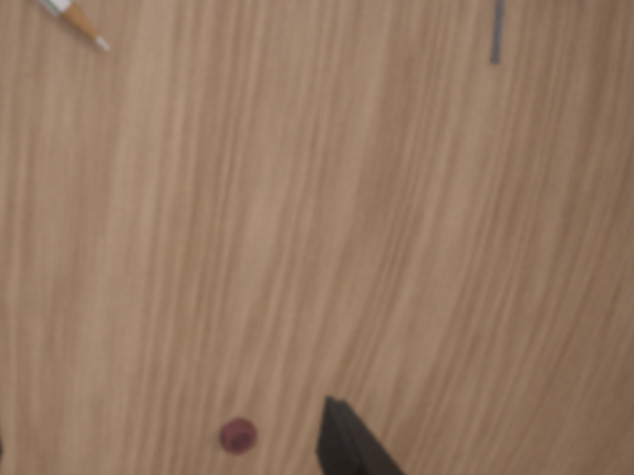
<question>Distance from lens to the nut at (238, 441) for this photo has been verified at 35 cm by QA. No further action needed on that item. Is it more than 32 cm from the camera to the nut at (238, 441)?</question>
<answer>yes</answer>
